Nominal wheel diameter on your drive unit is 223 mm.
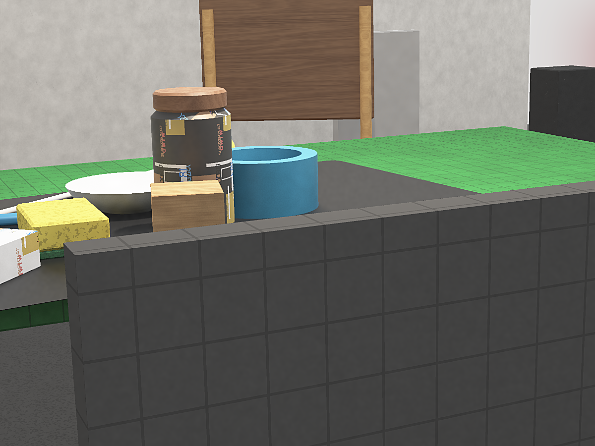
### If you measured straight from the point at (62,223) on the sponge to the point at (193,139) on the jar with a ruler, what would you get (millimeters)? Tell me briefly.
Around 119 mm, point to point.

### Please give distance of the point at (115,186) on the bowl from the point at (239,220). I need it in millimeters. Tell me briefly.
About 162 mm, straight-line.

